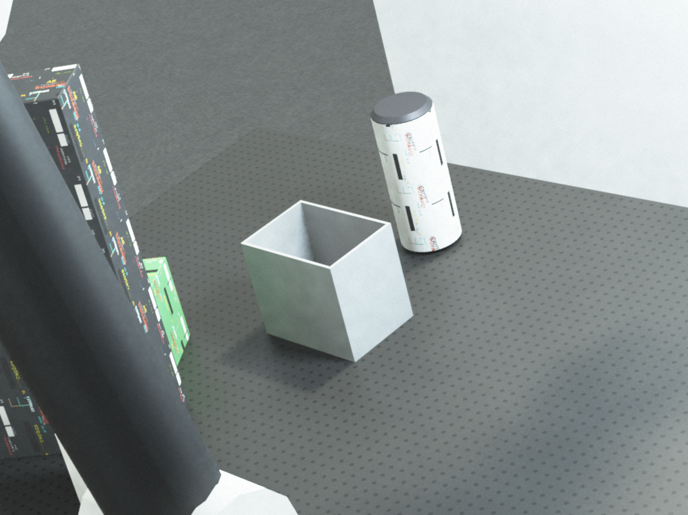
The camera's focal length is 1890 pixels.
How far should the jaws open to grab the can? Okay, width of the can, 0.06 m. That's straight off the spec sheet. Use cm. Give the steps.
Actual size ≈ 6.0 cm (your figure)
There's nothing to calculate: the width is 6.0 cm.
